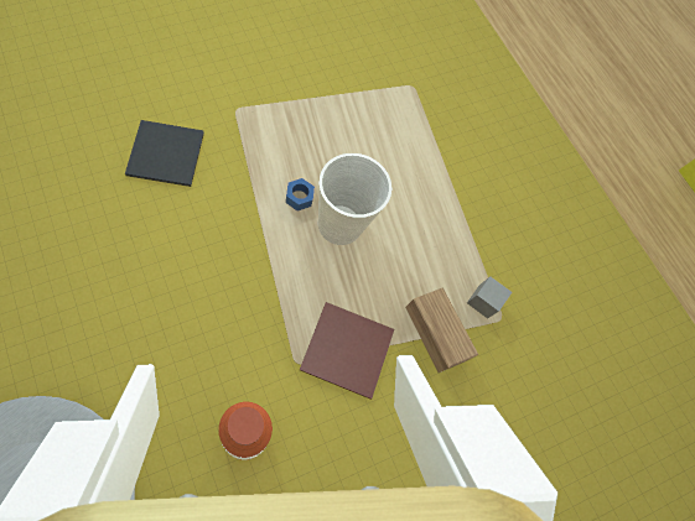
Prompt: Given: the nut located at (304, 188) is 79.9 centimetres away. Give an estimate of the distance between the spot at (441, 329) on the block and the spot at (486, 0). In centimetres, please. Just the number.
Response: 208

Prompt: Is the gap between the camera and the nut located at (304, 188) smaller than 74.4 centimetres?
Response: No.

